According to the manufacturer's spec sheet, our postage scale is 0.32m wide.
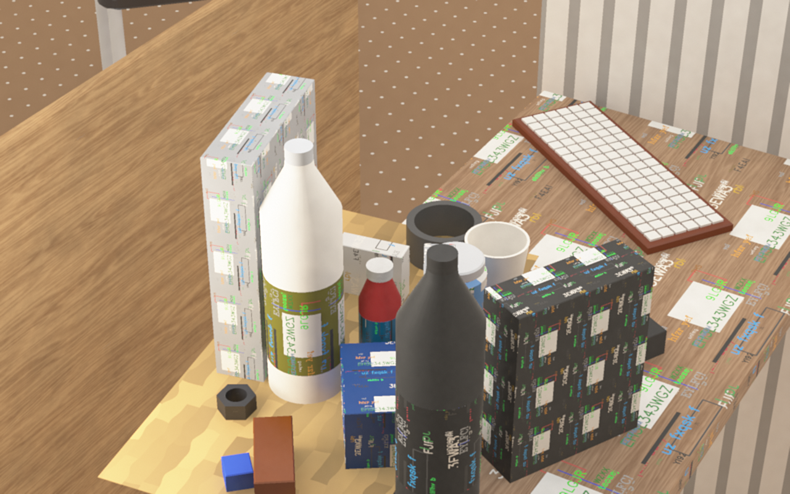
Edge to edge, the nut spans 0.04m.
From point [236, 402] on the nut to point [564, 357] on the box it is 0.38m.
